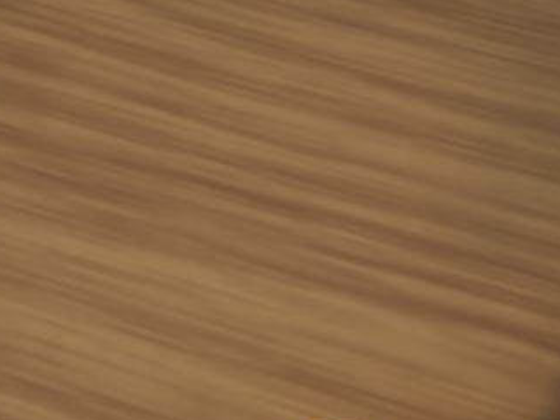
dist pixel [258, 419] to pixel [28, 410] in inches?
2.7 inches

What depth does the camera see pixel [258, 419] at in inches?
8.9 inches

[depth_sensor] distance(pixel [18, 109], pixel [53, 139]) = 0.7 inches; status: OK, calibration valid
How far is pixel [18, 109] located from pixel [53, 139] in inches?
0.7 inches

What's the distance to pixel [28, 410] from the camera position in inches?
9 inches

